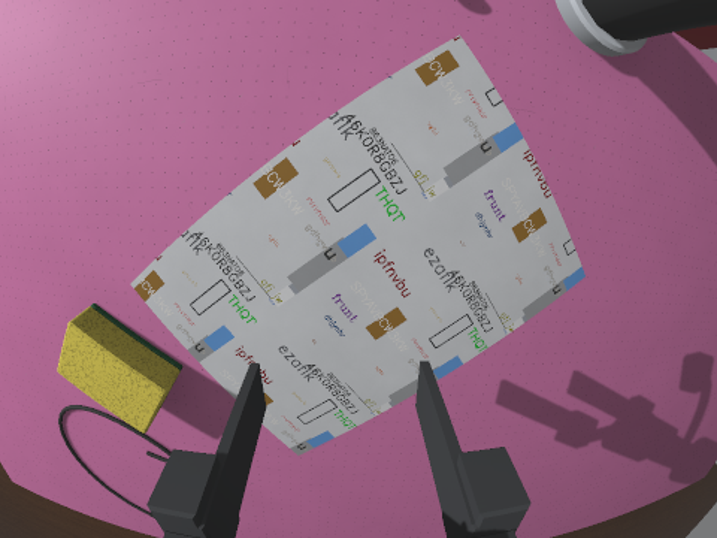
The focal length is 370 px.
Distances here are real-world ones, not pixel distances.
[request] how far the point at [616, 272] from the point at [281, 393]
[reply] 0.303 meters.
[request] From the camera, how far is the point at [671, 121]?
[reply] 0.224 meters.
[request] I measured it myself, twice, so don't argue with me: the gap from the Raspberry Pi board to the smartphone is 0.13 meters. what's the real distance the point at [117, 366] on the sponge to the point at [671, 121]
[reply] 0.499 meters.
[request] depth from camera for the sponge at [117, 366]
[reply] 0.224 meters.
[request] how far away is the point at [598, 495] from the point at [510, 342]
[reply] 0.365 meters.
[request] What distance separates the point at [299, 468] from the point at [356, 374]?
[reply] 0.126 meters.
